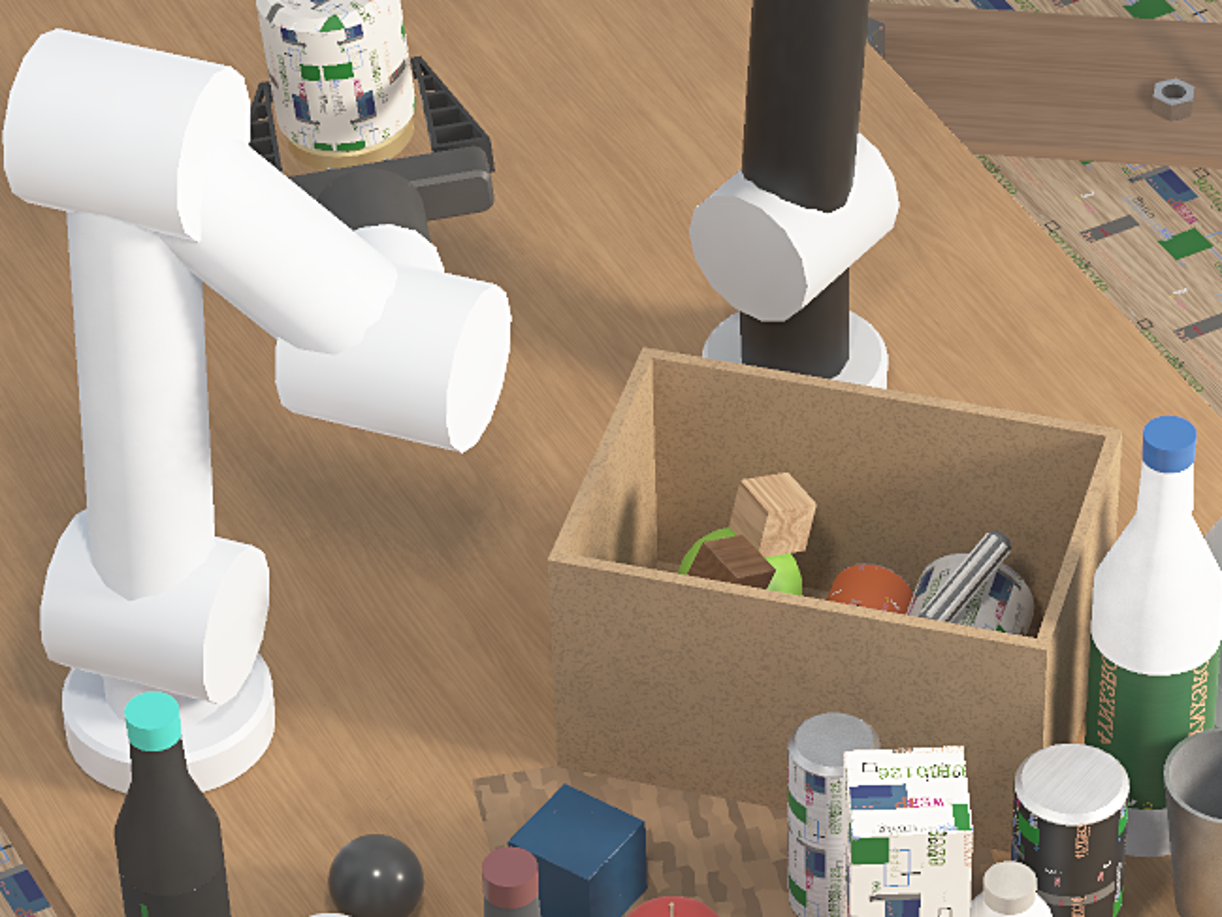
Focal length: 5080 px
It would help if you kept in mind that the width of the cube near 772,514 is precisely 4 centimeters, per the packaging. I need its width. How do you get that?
Physical size ≈ 4.0 cm (as stated)
There's nothing to calculate: the width is 4.0 cm.
